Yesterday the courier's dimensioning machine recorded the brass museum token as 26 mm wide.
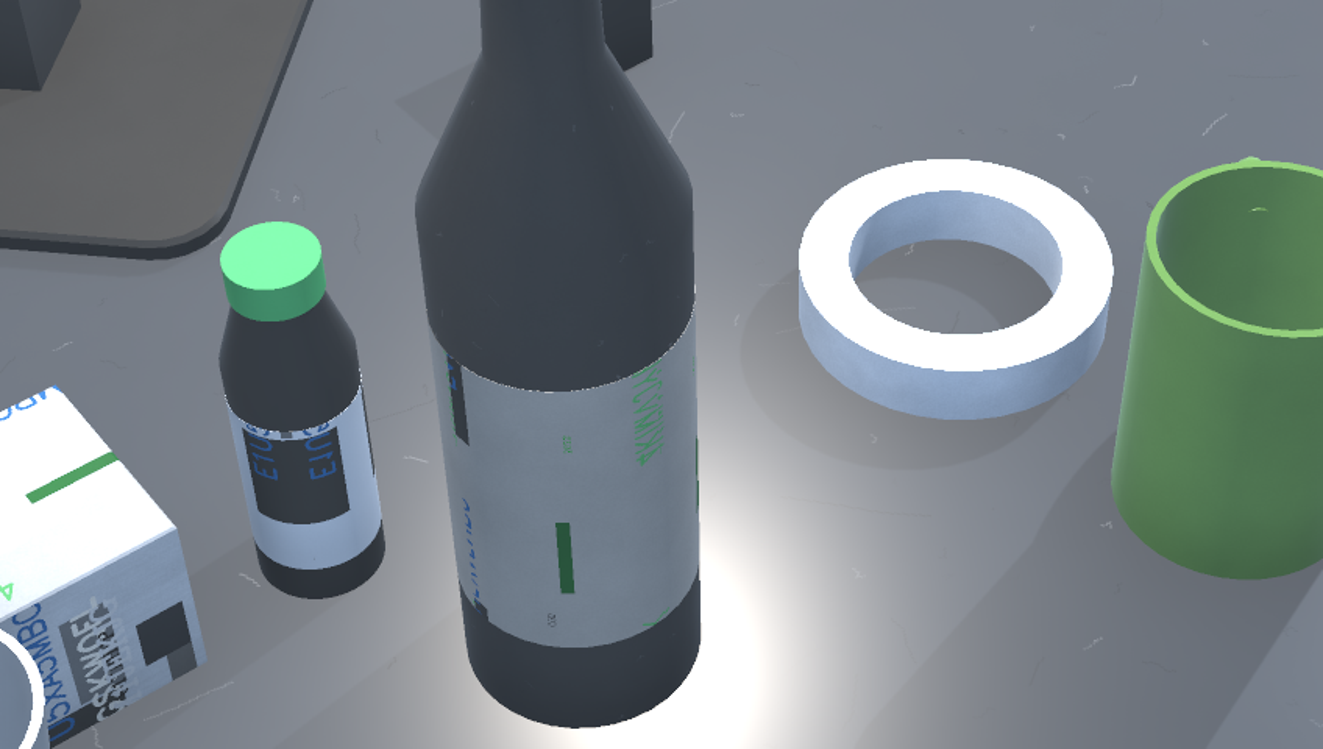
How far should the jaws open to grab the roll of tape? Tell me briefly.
Something like 109 mm.

